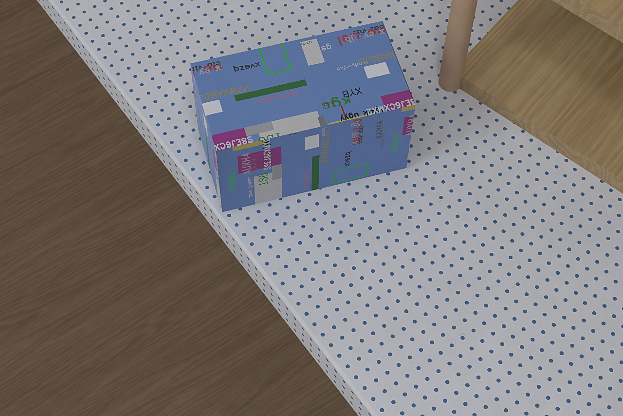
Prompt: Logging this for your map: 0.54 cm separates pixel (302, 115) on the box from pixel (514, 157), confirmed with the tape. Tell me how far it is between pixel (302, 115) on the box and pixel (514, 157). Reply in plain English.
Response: Roughly 16 cm. The 0.54 cm figure must have the wrong number or unit.

